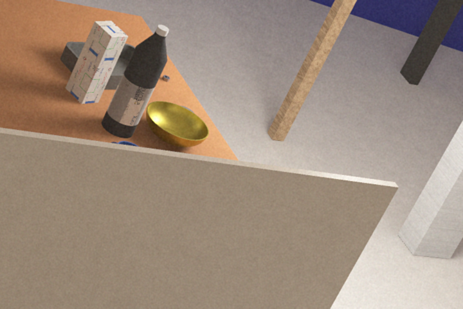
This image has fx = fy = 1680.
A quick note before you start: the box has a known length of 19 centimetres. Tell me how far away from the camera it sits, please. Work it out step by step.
Actual size = 19.0 cm (as stated)
Endpoints: (79, 100), (113, 23)
Apparent size = sqrt((113 - 79)**2 + (100 - 23)**2) = 84 px
Depth = focal length * actual size / apparent size = 1680 * 19.0 / 84 = 380.0 cm
